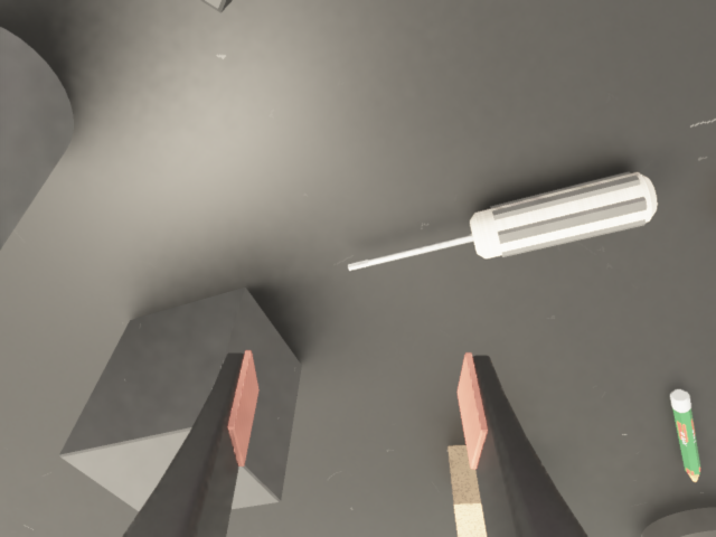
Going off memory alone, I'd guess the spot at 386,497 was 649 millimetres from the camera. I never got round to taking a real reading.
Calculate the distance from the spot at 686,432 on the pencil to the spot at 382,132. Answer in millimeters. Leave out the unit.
276

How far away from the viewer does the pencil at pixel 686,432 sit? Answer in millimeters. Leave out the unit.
320

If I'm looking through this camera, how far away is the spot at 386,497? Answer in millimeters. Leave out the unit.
410

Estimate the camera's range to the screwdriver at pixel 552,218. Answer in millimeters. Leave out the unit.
208

